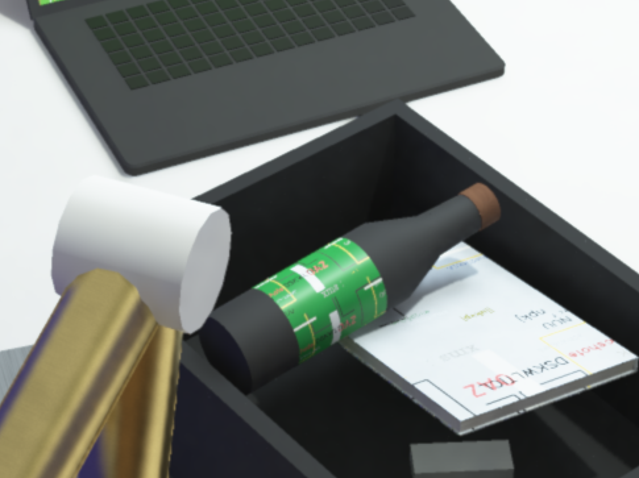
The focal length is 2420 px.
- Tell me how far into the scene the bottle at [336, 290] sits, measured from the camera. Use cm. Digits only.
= 161
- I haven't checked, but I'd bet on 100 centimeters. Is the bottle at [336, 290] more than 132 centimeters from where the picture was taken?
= Yes.
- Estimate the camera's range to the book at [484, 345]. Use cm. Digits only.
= 164
